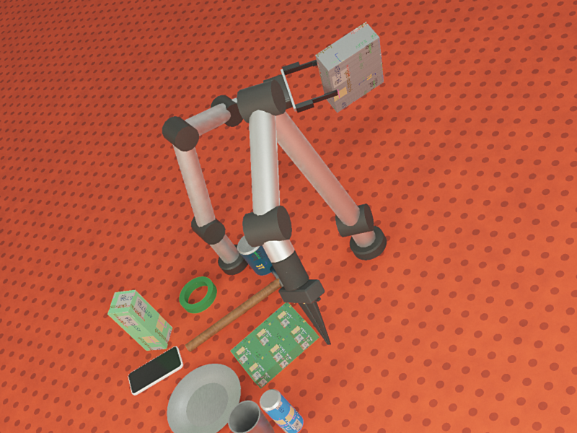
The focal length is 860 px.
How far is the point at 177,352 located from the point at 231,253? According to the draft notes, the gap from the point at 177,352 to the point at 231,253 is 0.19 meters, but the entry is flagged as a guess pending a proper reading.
Roughly 0.31 meters.
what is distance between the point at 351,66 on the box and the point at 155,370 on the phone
Roughly 0.97 meters.
